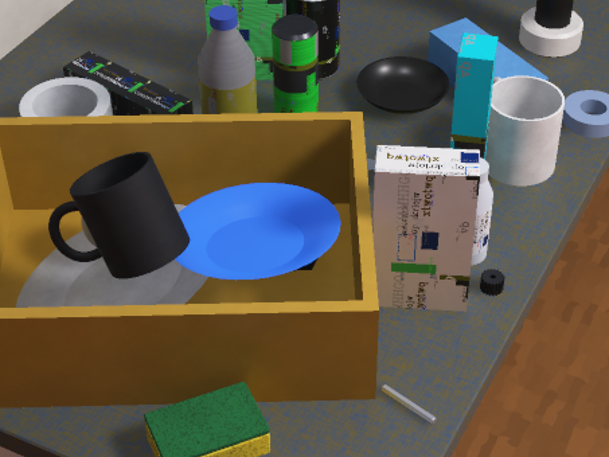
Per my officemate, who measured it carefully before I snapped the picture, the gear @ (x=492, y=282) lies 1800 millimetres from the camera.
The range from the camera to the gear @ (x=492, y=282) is 1800 millimetres.
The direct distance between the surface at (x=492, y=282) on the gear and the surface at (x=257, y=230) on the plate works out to 341 millimetres.
